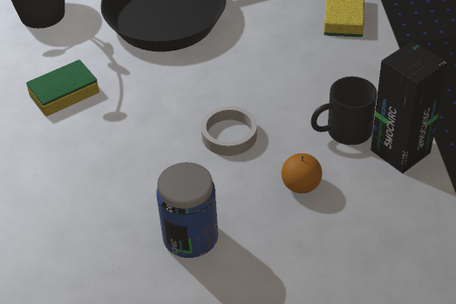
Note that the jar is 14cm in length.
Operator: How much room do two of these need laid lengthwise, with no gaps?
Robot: 28cm
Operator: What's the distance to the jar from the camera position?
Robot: 115.8cm
